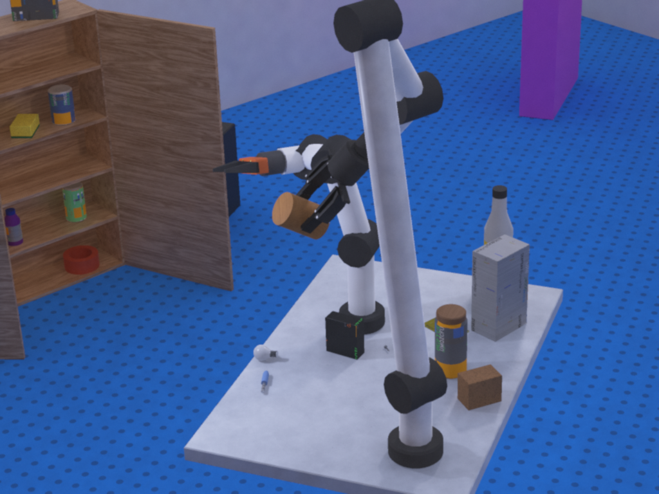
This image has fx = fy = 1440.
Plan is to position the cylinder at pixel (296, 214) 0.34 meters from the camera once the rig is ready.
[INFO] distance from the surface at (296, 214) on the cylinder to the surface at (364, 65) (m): 0.39
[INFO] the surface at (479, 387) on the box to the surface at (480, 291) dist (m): 0.26
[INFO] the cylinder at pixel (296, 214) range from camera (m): 2.56
